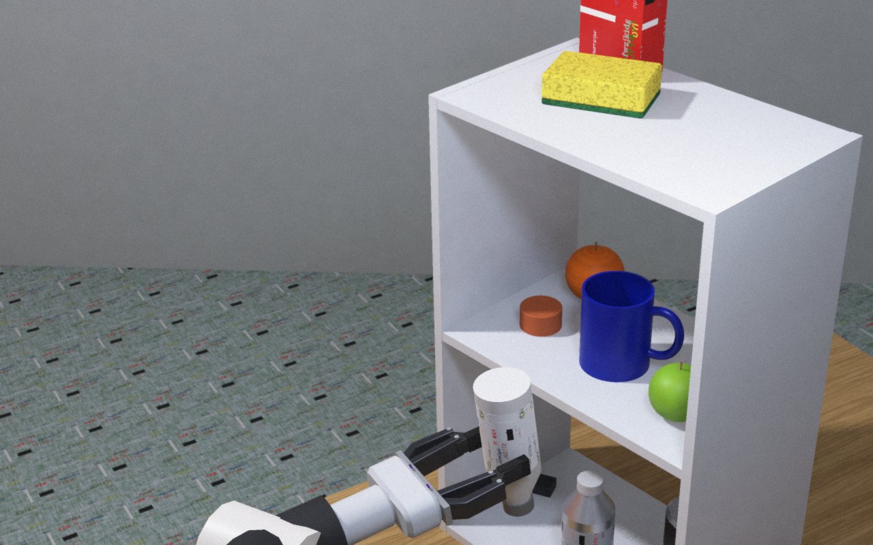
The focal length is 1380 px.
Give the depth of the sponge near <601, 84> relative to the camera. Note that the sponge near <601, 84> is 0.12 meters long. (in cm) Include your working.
Actual size ≈ 12.0 cm (as stated)
Opposite edges: (542, 76), (659, 92)
Apparent size = sqrt((659 - 542)^2 + (92 - 76)^2) = 118 px
Distance from the camera = focal length * actual size / apparent size = 1380 * 12.0 / 118 = 140.3 cm
